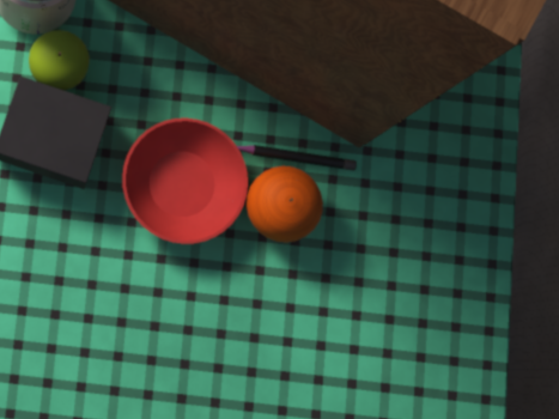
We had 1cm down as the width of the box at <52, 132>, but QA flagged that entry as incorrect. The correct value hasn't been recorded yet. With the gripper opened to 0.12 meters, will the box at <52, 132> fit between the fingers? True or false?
true
